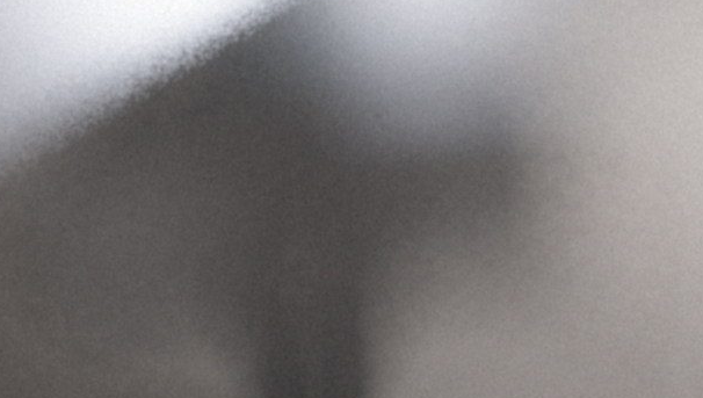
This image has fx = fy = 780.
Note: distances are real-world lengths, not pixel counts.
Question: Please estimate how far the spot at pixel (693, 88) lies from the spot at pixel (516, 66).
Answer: Roughly 2 cm in a straight line.

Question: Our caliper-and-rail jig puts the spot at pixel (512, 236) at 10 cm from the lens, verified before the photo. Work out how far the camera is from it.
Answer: That's 10 cm.

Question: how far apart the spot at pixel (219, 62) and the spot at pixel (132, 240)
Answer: It comes to 3 cm.

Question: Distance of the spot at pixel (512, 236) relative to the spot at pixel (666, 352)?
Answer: 3 cm

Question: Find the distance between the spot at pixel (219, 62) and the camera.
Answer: The camera is 9 cm from the spot at pixel (219, 62).

